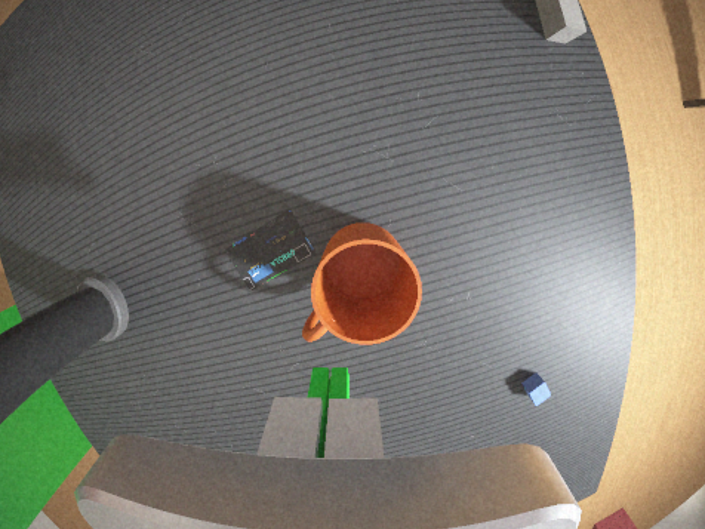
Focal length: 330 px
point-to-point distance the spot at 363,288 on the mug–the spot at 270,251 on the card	11 cm.
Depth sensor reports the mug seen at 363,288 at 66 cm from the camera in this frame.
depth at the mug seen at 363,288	66 cm.
